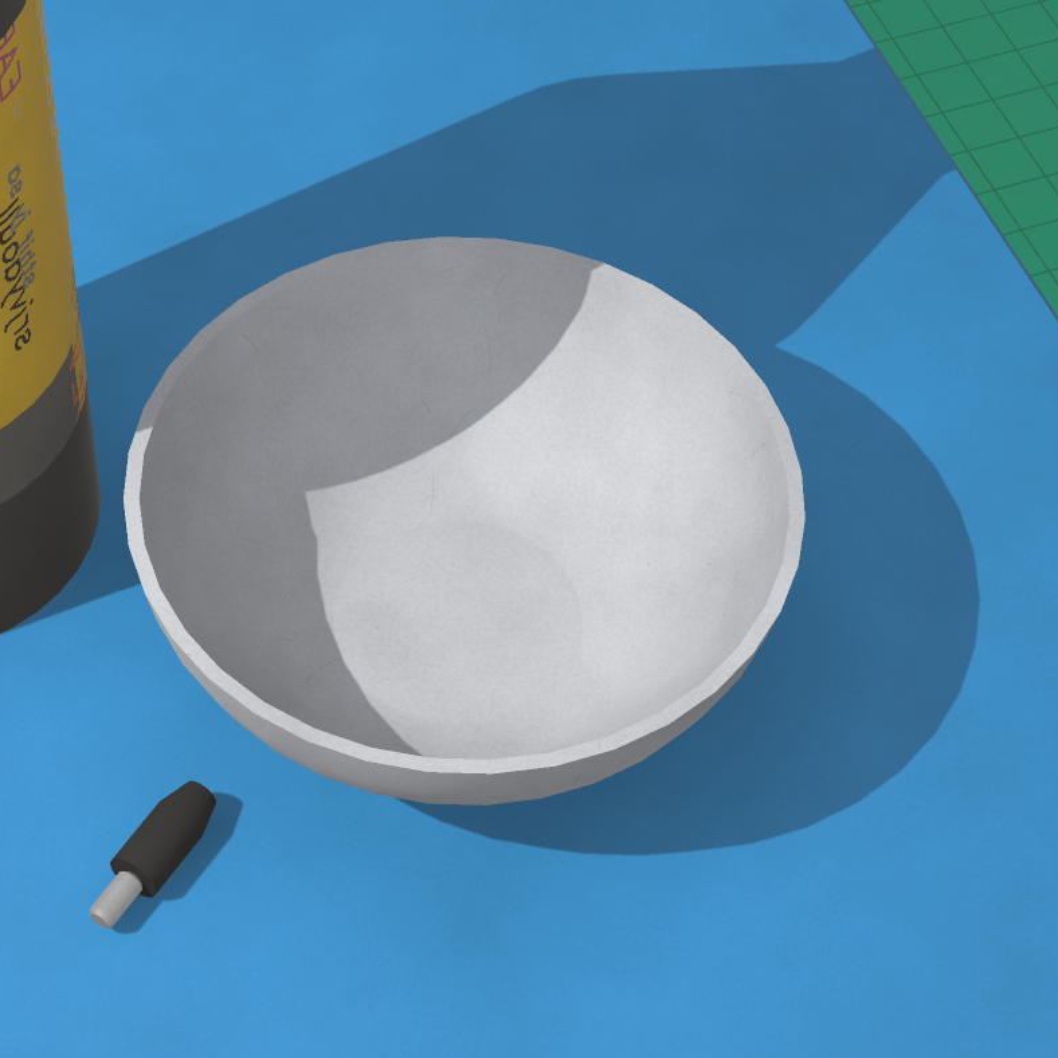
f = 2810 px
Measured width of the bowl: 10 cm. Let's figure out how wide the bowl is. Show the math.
Real size = 10.0 cm (given)
No estimate is needed, so the answer is 10.0 cm.
